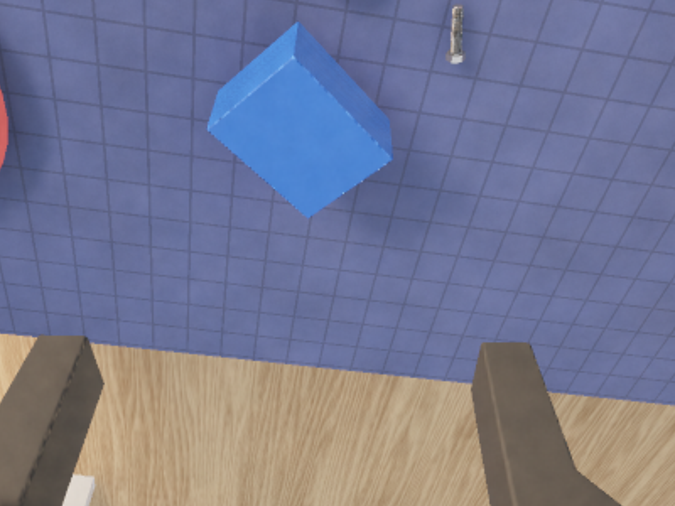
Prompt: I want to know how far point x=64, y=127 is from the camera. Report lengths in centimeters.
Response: Approximately 39.9 cm.

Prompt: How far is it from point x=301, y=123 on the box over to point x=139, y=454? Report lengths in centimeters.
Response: Just about 159.8 cm.

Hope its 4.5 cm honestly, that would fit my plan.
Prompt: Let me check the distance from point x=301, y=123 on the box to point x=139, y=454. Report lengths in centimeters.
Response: Around 159.8 cm, point to point.

